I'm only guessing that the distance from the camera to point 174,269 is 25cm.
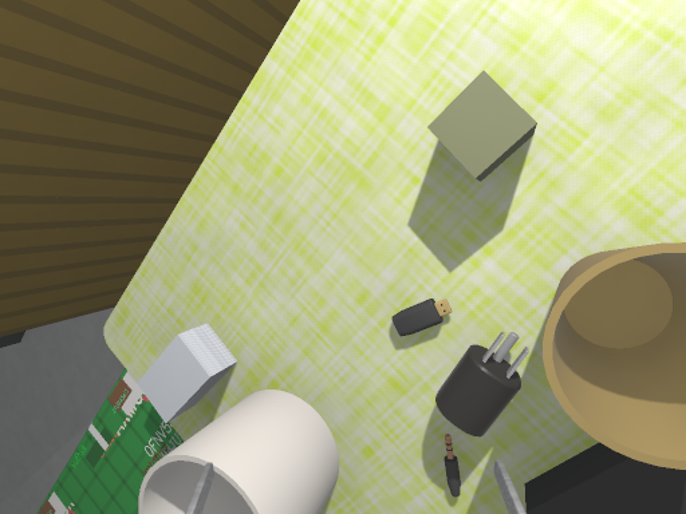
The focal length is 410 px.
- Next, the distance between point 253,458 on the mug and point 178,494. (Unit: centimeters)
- ~7.6 cm
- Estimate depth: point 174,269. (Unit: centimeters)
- ~29.9 cm
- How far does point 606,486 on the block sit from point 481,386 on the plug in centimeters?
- ~7 cm
